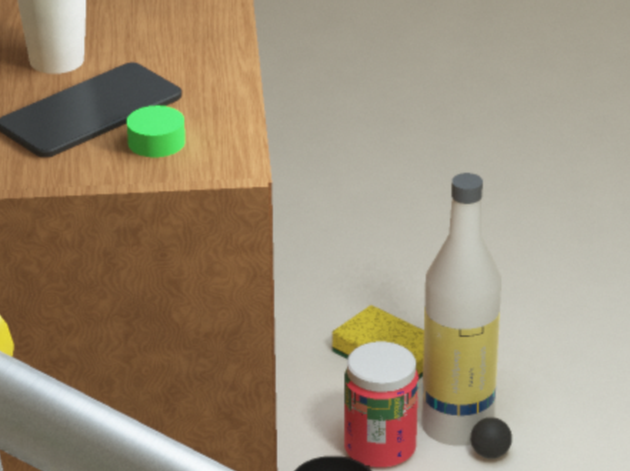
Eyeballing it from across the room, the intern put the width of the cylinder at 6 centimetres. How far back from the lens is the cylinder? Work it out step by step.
Physical size ≈ 4.7 cm
Edge pixels: (127, 131), (183, 131)
Size in pixels = 183 - 127 = 56 px
Focal length ≈ 2320 px
Distance = focal length × physical size / size in pixels = 2320 × 4.7 / 56 = 194.7 cm
